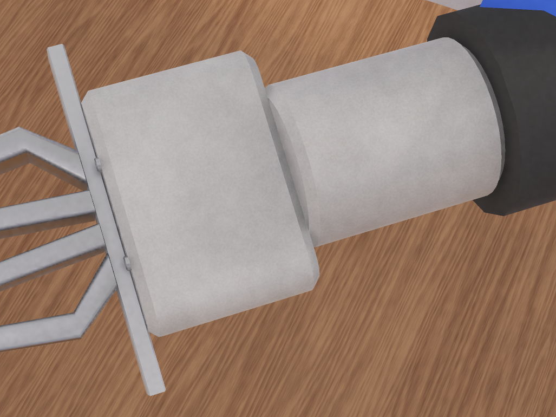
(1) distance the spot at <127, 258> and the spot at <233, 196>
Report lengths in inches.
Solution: 1.6 inches
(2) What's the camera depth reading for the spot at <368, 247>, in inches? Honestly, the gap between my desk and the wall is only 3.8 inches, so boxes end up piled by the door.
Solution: 51.8 inches
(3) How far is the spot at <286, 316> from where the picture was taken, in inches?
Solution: 49.8 inches
